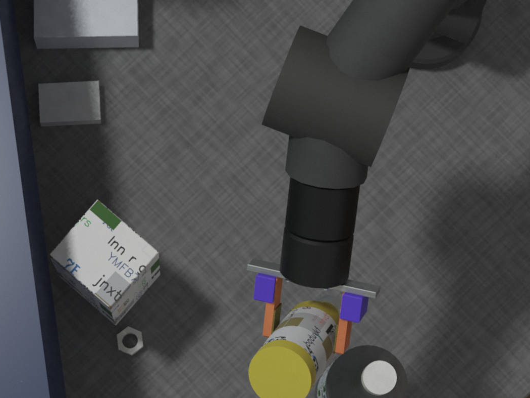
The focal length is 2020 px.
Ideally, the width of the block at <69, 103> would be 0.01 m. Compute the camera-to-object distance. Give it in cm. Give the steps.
Physical span ≈ 4.5 cm
Edge pixels: (68, 82), (70, 124)
Span in pixels = √((70 − 68)² + (124 − 82)²) = 42 px
Depth = focal length × physical span ÷ span in pixels = 2020 × 4.5 ÷ 42 = 216.4 cm
